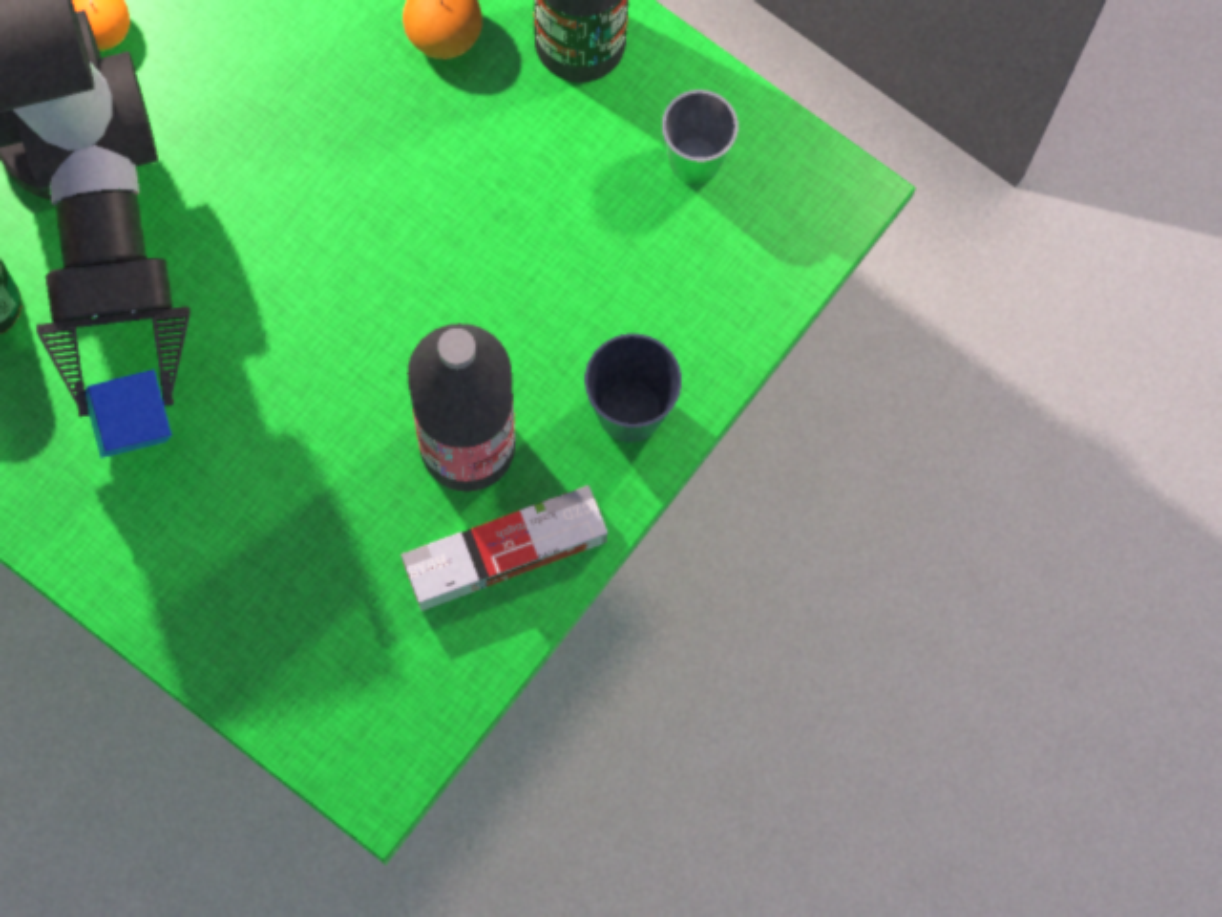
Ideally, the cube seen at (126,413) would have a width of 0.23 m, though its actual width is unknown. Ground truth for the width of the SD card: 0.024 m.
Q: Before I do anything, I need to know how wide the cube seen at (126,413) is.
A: 0.06 m.
